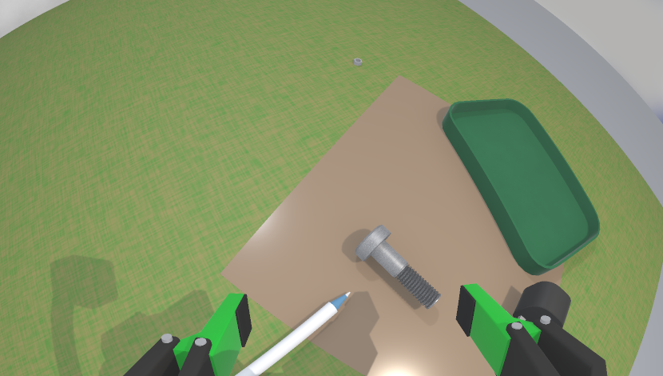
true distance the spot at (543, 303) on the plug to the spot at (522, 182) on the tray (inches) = 6.3
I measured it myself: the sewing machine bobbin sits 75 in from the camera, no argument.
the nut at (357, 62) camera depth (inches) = 14.6
